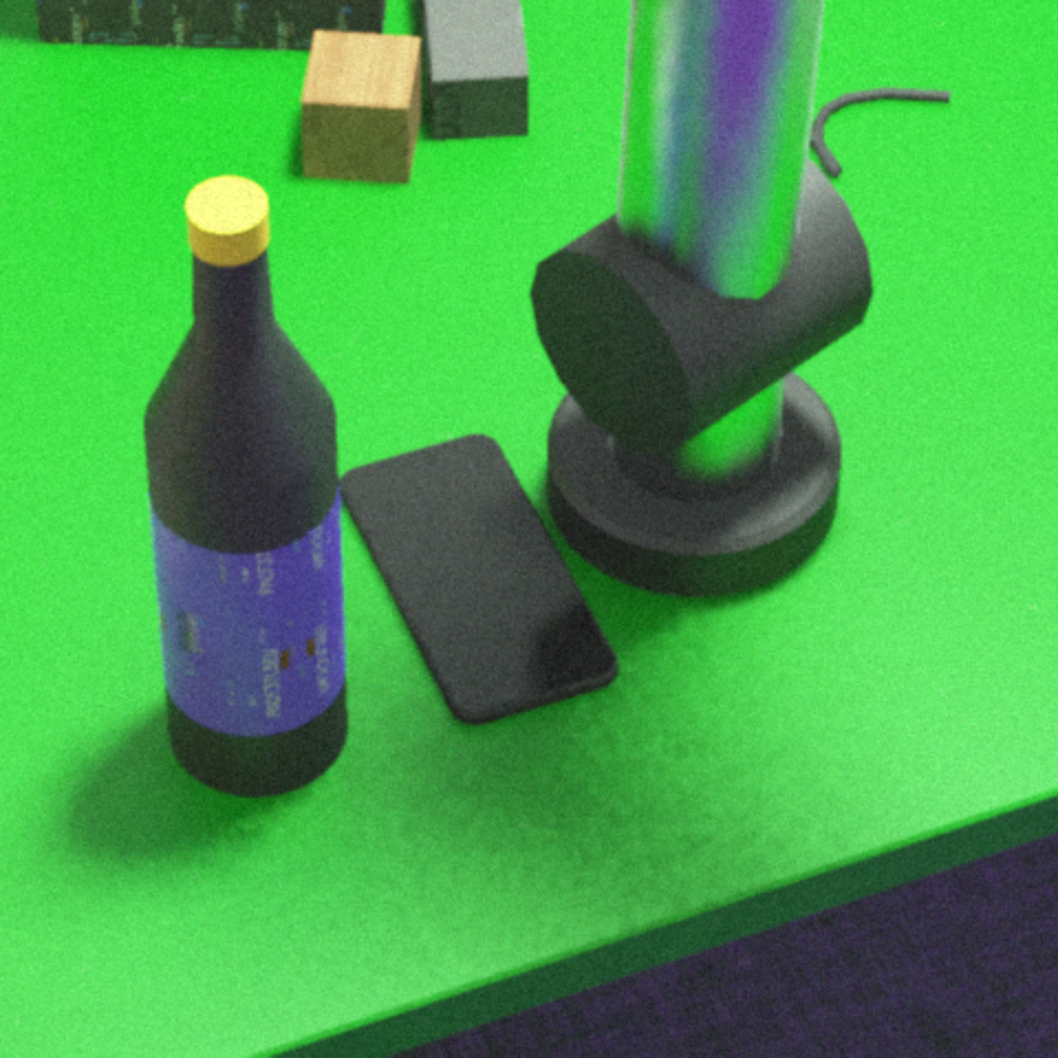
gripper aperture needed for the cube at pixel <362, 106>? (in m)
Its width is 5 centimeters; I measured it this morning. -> It's 0.05 meters.
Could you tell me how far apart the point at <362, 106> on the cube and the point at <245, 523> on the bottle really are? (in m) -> Straight line: 0.36 meters.
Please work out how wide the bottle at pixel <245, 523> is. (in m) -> 0.07 meters wide.
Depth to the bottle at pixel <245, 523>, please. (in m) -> Depth: 1.59 meters.
